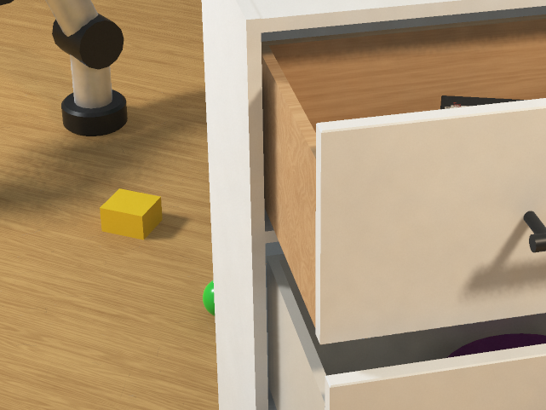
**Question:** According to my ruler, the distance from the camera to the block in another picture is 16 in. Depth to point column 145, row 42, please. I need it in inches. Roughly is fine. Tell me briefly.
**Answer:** Point column 145, row 42 has a depth from the camera of 83 in.

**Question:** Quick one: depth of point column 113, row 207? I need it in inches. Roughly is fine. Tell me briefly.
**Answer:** Along the camera's viewing axis, point column 113, row 207 is 62 in out.

